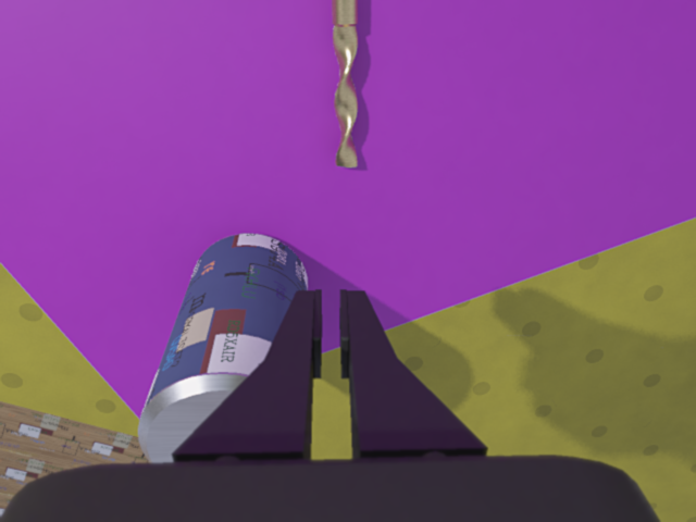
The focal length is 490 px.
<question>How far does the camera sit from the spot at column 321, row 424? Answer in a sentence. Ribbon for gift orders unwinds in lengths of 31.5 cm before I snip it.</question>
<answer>The scene depth at the spot at column 321, row 424 is 35.9 cm.</answer>
